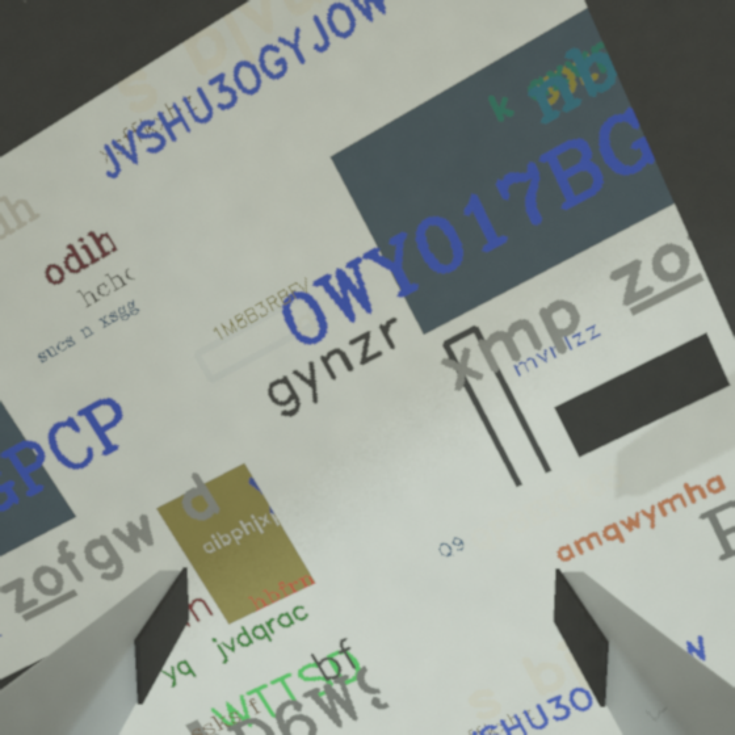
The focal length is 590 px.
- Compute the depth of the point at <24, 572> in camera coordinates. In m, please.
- 0.152m
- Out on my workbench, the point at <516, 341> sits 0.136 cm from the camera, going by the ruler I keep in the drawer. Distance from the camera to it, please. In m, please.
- 0.136 cm can't be right. It looks like about 0.136m.
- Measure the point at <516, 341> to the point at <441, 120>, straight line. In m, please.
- 0.051m
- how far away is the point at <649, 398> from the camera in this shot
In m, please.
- 0.137m
